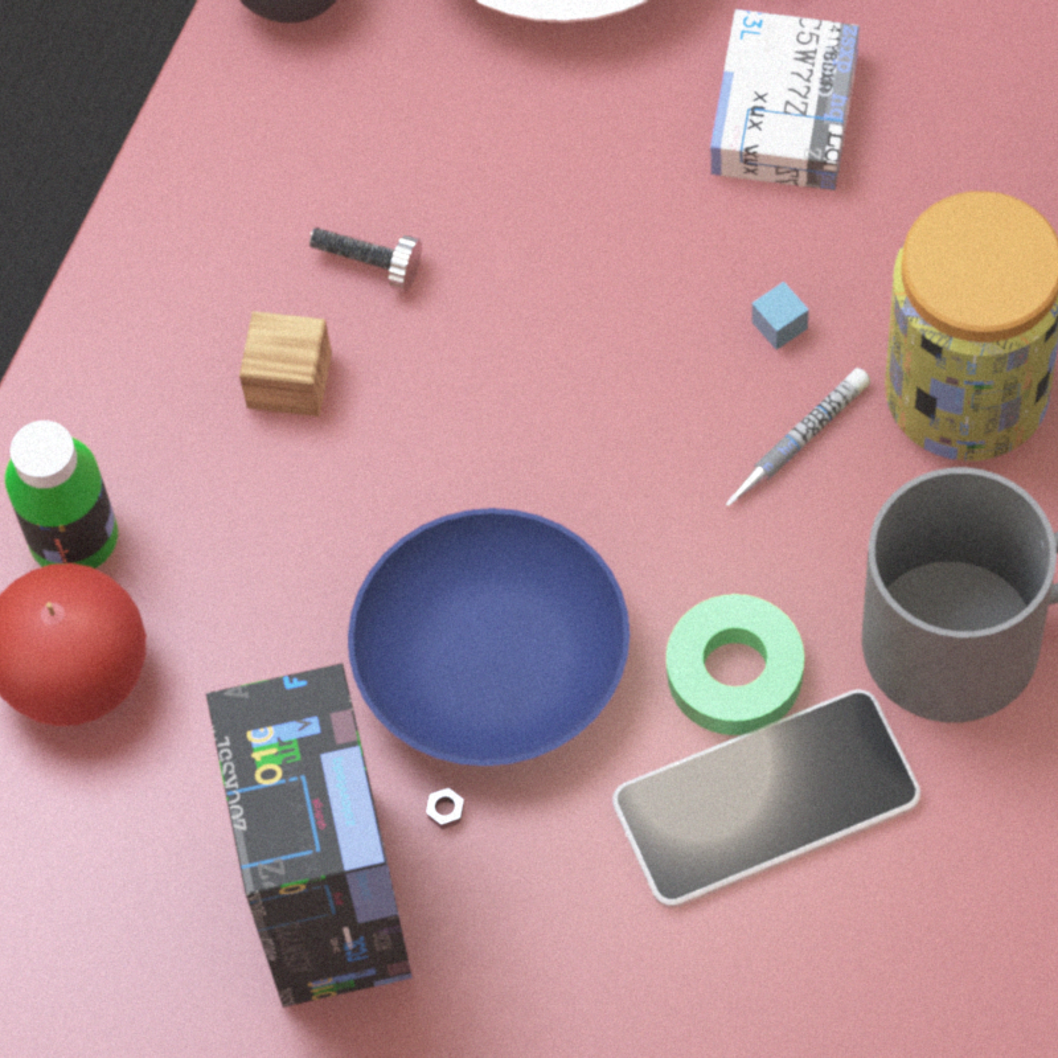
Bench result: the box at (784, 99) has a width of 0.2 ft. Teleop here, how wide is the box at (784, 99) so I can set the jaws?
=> 0.2 ft.
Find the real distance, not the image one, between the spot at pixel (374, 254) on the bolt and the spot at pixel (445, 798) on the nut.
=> 0.9 ft.
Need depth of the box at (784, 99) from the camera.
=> 5.9 ft.
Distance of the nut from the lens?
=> 5.5 ft.
